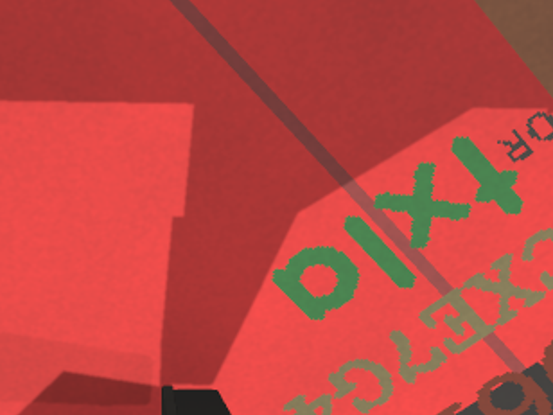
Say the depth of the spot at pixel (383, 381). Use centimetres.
~12.7 cm.
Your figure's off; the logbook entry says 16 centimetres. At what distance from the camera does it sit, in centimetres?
16 cm.
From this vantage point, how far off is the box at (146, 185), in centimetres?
~13.9 cm.
